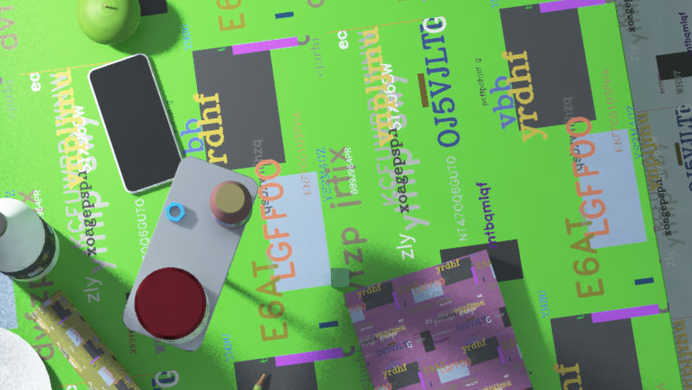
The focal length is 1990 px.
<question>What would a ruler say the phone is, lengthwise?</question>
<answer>I'd put the phone at 15cm.</answer>
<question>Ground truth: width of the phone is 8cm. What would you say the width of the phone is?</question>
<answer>Using the given value, 8cm.</answer>
